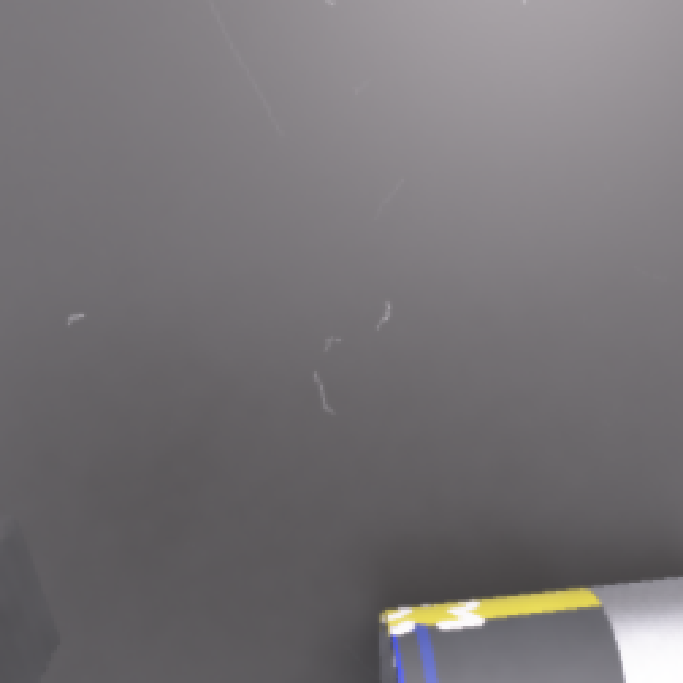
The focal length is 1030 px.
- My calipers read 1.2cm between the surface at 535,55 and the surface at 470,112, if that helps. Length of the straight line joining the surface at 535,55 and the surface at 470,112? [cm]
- 1.2cm.
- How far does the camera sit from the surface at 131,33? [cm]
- 14cm.
